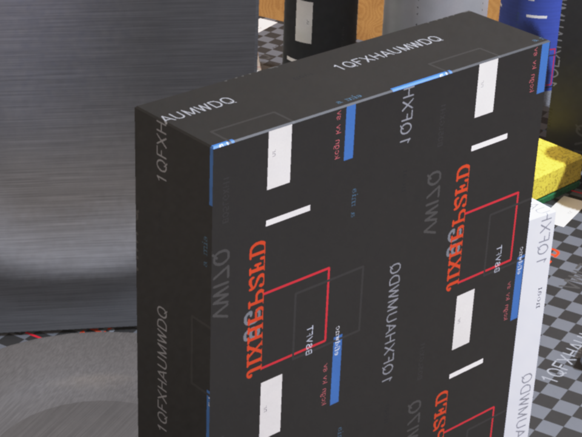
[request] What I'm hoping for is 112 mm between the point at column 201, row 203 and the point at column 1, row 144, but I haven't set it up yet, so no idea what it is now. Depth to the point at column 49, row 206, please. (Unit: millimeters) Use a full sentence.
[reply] The camera is separated from the point at column 49, row 206 by 1015 mm.
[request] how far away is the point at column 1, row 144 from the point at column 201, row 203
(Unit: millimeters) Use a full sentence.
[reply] The straight-line distance between the point at column 201, row 203 and the point at column 1, row 144 is 361 mm.
